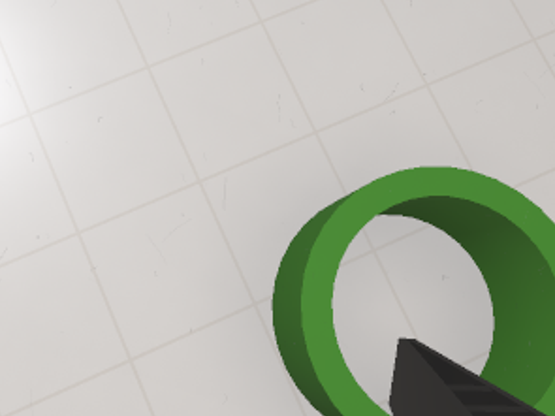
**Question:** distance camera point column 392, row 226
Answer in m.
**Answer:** 0.31

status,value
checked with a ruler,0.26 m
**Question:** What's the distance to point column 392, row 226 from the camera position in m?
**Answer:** 0.26

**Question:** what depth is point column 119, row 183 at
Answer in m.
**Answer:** 0.244

